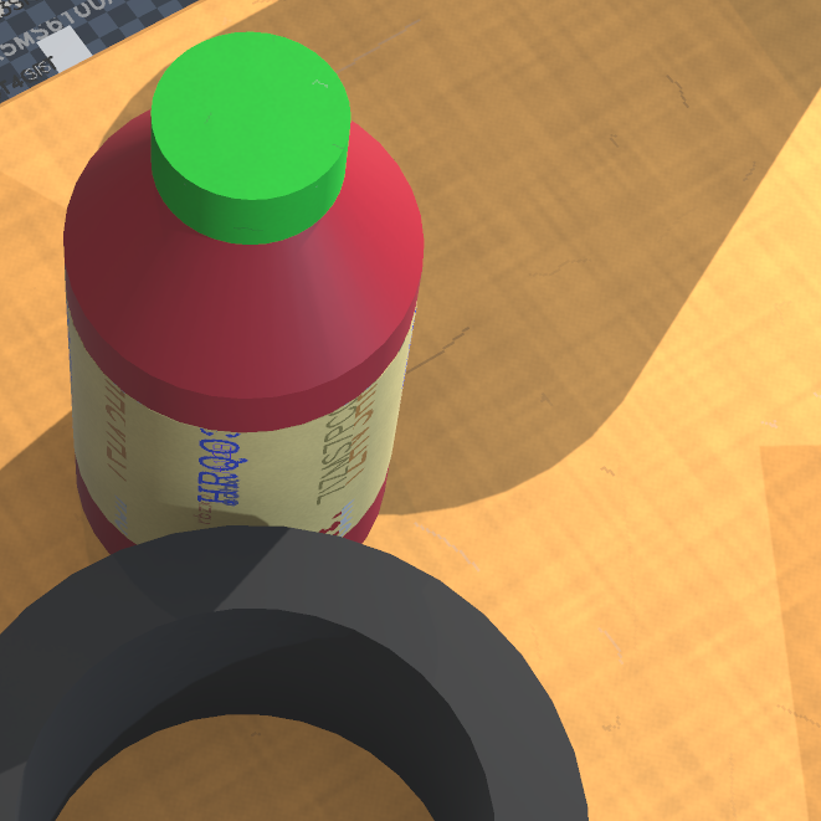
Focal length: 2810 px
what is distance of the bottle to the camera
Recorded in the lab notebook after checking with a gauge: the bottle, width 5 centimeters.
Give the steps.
Actual size = 5.0 cm (your figure)
Opposite edges: (66, 297), (419, 283)
Apparent size = sqrt((419 - 66)^2 + (297 - 283)^2) = 353 px
Distance = focal length * actual size / apparent size = 2810 * 5.0 / 353 = 39.8 cm
